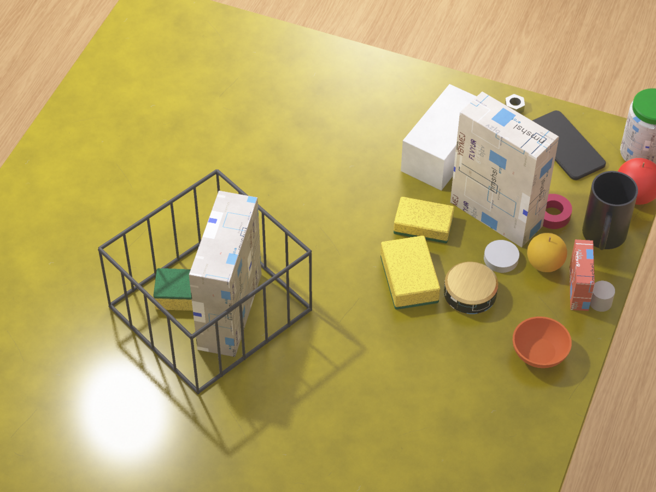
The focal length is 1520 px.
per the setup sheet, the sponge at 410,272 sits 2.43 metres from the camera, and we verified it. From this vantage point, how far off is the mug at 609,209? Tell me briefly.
The depth is 2.43 metres.

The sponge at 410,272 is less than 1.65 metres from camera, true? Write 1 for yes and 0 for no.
0

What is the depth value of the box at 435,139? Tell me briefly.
The depth is 2.55 metres.

